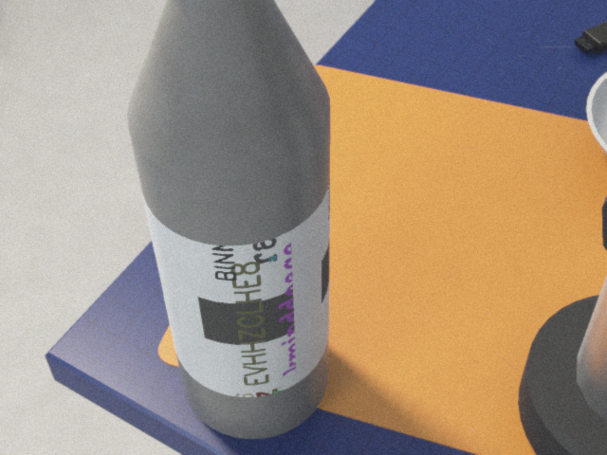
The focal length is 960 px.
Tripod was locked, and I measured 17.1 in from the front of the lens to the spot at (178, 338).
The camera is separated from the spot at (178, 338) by 17.1 in.
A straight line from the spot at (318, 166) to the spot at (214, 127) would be 1.9 in long.
